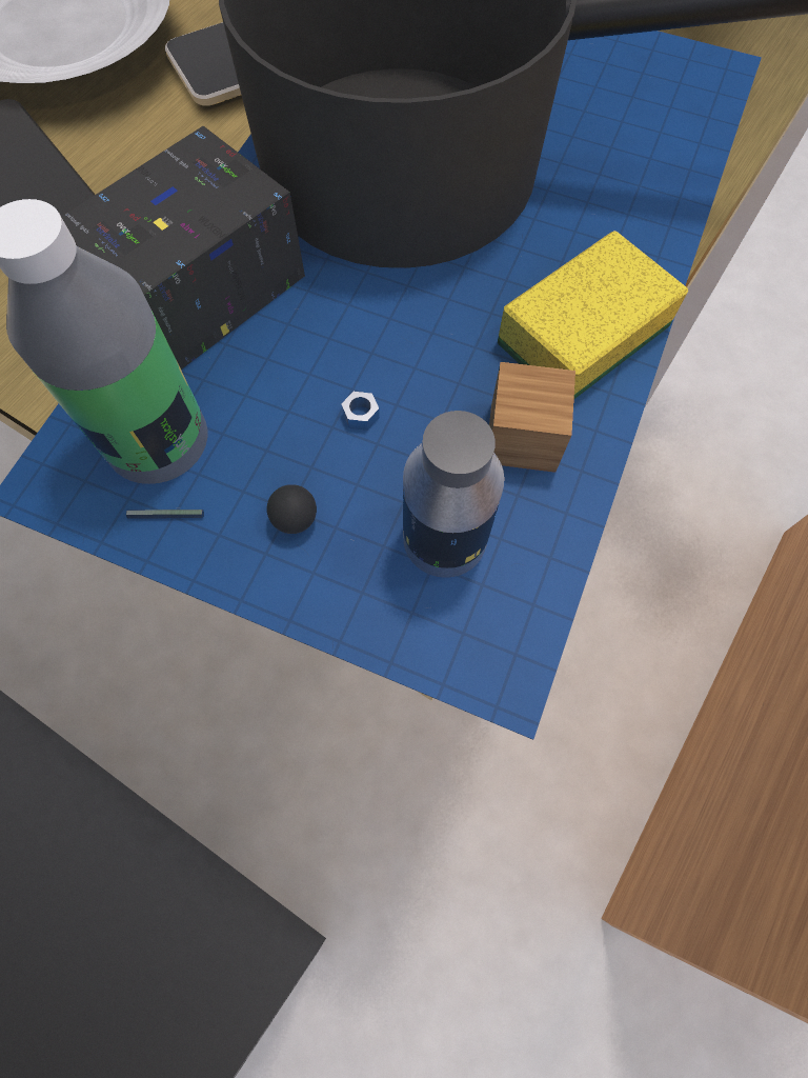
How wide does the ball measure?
Approx. 0.025 meters
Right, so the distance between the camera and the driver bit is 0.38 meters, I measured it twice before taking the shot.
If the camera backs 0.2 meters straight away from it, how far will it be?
0.58 meters
